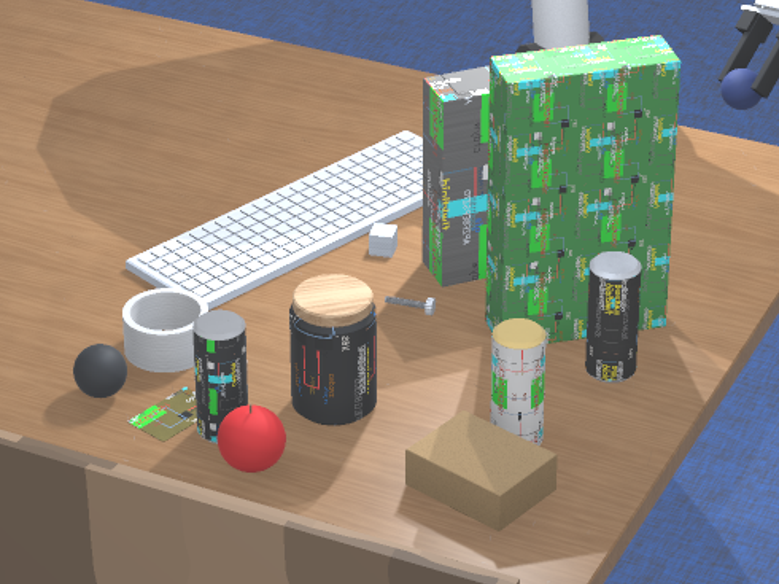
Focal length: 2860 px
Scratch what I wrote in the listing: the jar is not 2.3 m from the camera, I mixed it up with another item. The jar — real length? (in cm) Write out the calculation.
Distance ≈ 293.0 cm
Edge pixels: (333, 274), (333, 425)
Size in the image = 425 − 274 = 151 px
True size = distance × size in the image ÷ focal length = 293.0 × 151 ÷ 2860 = 15.5 cm
